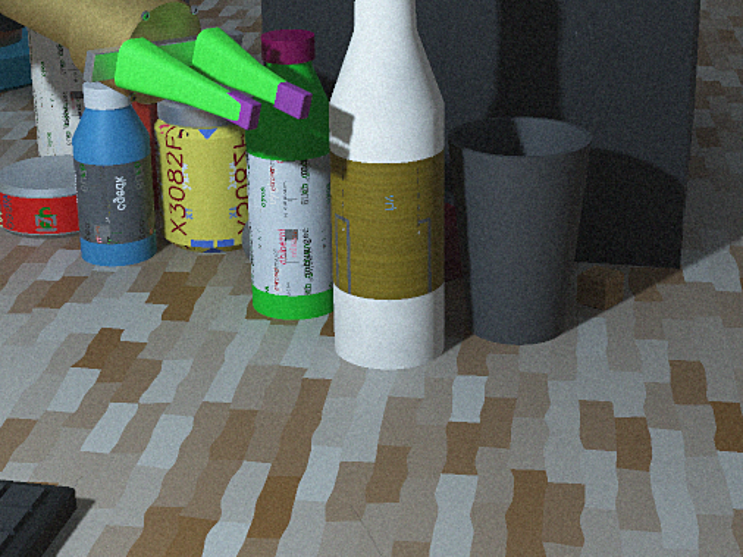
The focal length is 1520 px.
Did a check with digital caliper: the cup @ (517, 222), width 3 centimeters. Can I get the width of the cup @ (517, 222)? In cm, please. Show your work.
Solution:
Physical size: about 3.0 cm (from the question)
There's nothing to calculate: the width is 3.0 cm.
